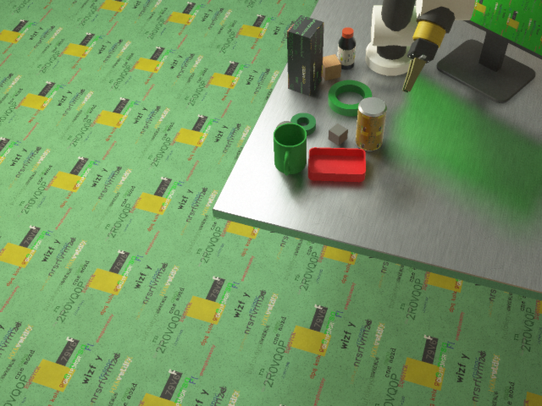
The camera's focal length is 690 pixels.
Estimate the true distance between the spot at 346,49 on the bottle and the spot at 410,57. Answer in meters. ~0.32 m
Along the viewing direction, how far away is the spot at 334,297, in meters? ~2.19 m
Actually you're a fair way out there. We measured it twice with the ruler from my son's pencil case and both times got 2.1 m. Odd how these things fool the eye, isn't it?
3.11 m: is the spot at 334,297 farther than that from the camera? no
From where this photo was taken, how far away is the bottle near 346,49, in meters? ~1.74 m
